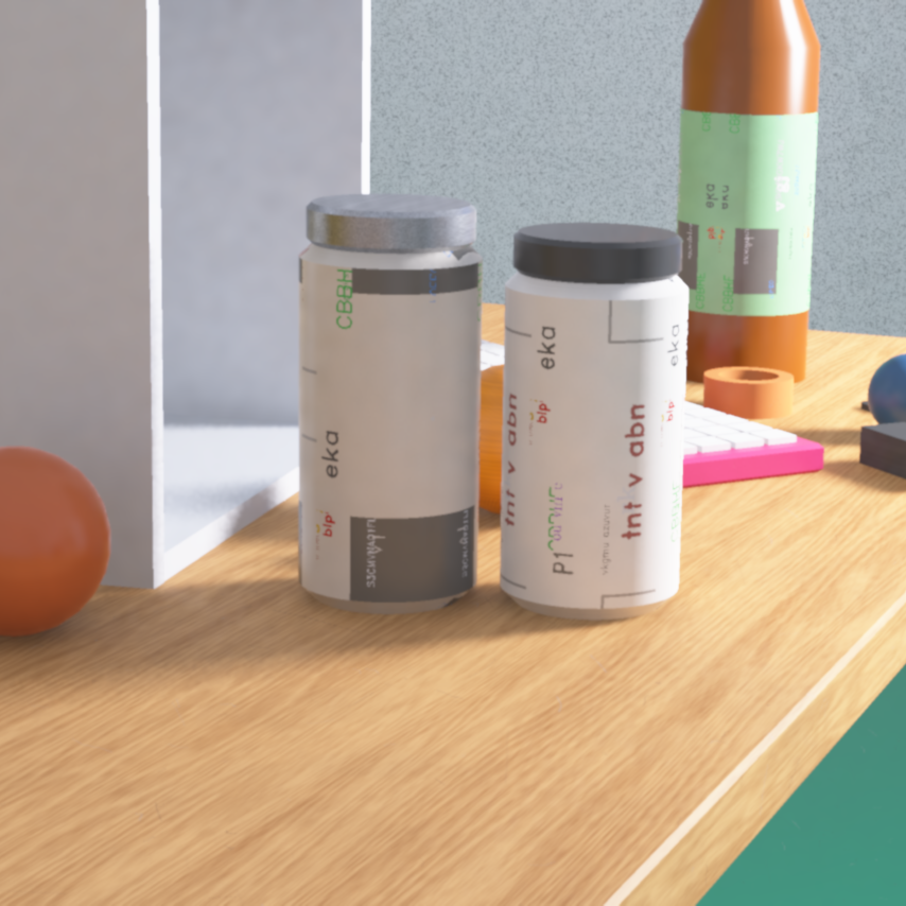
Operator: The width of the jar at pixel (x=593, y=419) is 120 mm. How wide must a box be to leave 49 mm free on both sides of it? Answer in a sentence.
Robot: That comes to 218 mm.
